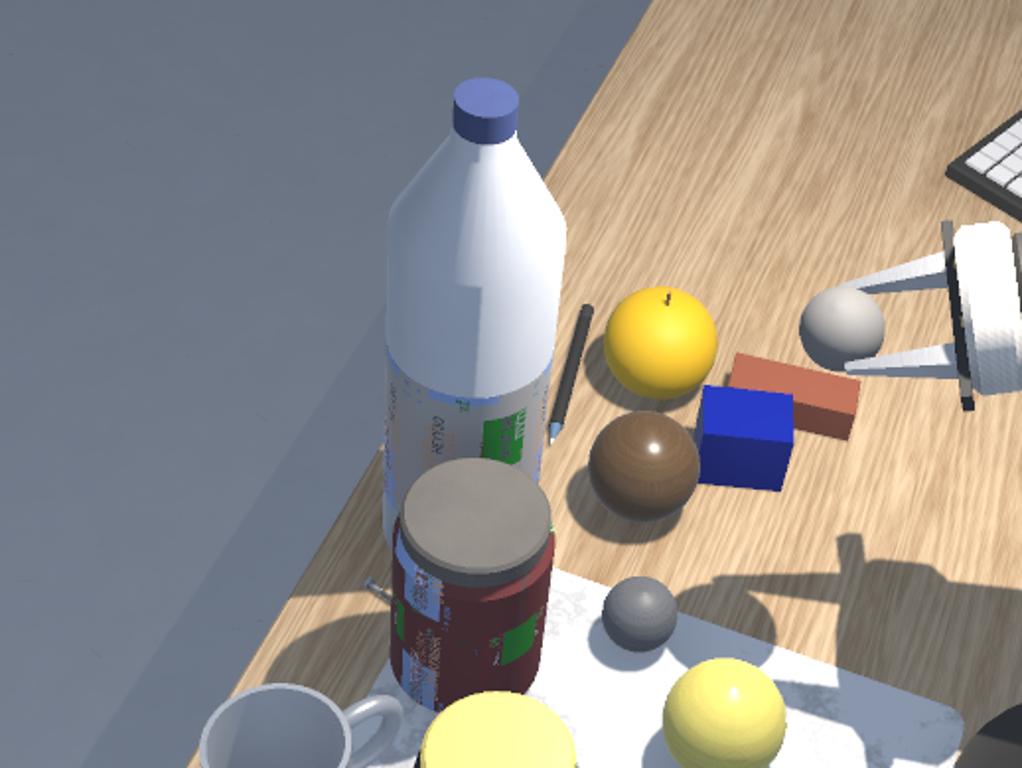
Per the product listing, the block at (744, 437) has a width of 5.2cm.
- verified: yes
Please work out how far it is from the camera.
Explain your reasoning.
True span ≈ 5.2 cm, as given
Edge pixels: (695, 433), (793, 444)
Span in the image = √((793 - 695)² + (444 - 433)²) = 99 px
Focal length ≈ 1780 px
Distance = focal length · true span / span in the image = 1780 · 5.2 / 99 = 93.5 cm
